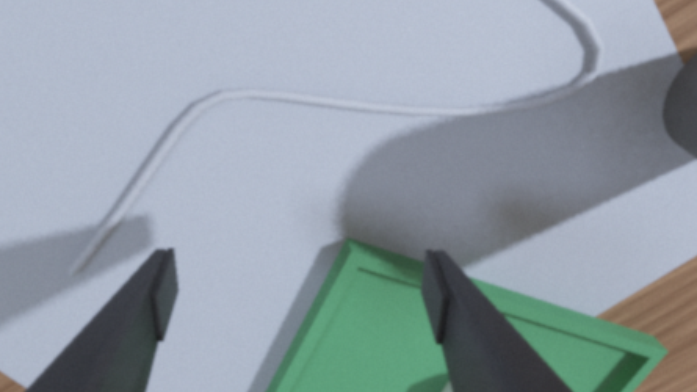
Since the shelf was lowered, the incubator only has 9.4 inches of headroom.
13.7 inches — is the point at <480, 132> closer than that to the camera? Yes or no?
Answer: Yes
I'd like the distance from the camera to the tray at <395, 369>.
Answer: Roughly 10.9 inches
